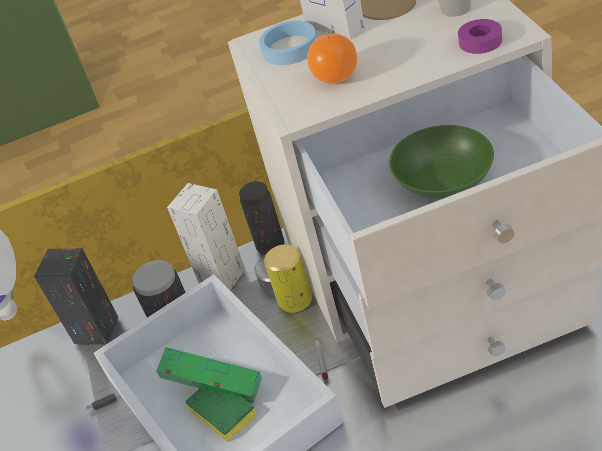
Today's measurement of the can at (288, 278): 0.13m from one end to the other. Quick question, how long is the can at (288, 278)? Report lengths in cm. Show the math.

Physical size ≈ 13.0 cm (your figure)
Answer: 13.0 cm
